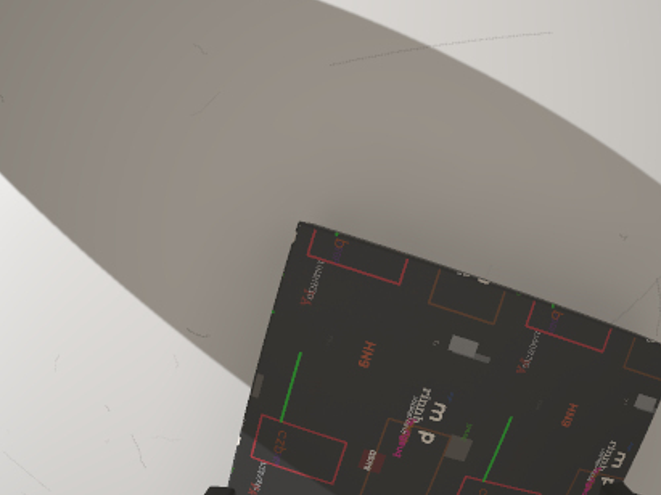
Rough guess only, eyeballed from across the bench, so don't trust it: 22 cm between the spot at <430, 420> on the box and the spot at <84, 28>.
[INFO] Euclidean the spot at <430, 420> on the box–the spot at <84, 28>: 19 cm
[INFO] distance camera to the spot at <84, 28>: 16 cm
